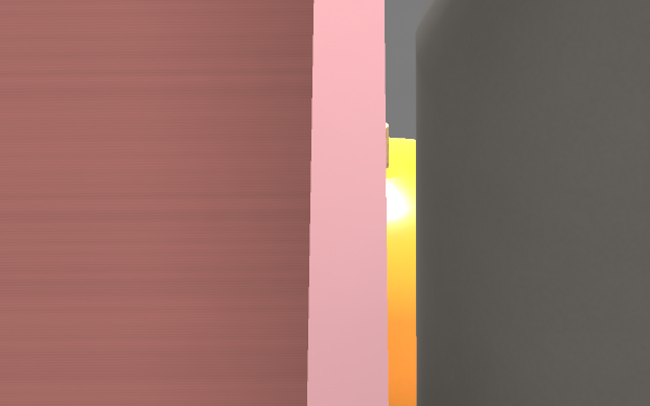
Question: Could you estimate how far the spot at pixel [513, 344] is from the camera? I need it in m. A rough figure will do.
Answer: 0.7 metres

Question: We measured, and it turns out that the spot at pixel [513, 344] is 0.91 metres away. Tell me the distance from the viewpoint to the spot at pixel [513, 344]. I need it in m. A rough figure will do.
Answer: 0.91 metres

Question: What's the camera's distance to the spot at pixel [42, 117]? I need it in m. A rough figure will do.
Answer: 1.2 metres

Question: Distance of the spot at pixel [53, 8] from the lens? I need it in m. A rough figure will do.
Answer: 1.18 metres

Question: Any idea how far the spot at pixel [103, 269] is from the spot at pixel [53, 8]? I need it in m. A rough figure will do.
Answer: 0.08 metres

